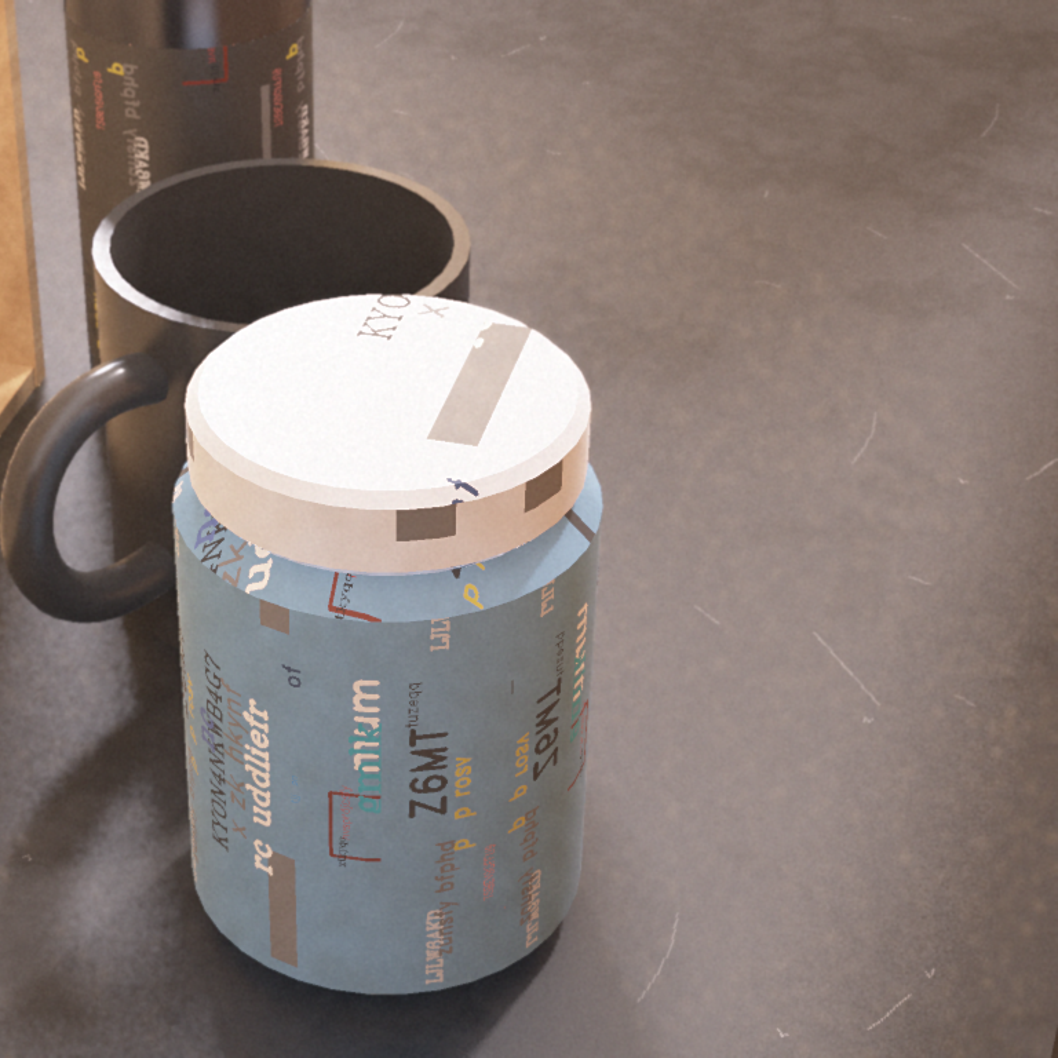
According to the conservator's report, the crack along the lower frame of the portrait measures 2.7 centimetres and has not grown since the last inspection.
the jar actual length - 11.4 centimetres
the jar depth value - 37.6 centimetres
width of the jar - 6.5 centimetres
